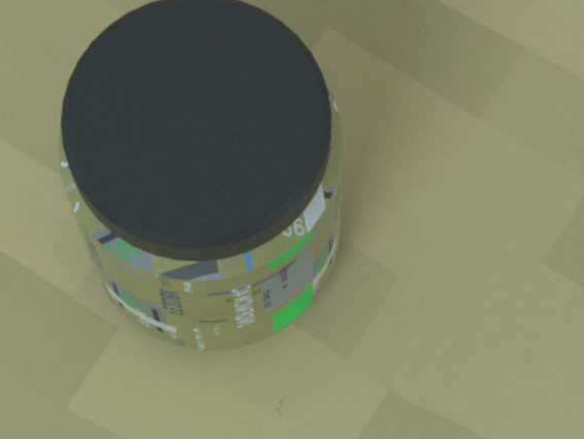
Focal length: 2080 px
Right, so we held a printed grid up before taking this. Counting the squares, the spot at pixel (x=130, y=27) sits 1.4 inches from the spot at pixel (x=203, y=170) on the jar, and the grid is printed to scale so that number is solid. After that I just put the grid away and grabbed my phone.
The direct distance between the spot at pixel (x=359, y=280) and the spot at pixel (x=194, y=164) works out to 3.6 inches.
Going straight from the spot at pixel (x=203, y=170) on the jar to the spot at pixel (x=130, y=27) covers 1.4 inches.
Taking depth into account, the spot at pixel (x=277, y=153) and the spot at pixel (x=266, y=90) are 0.6 inches apart.
